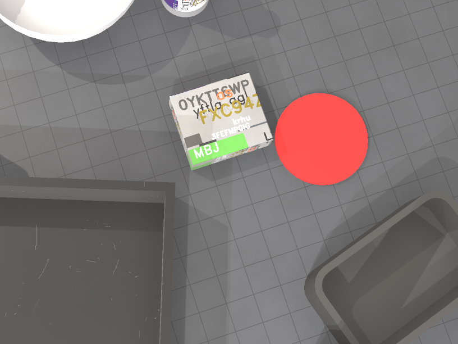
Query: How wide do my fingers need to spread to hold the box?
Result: 8.7 cm
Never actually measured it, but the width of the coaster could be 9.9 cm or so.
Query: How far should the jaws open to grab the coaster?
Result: 9.6 cm
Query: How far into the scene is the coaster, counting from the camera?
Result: 81.7 cm
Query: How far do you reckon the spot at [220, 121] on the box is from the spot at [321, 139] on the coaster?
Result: 11 cm
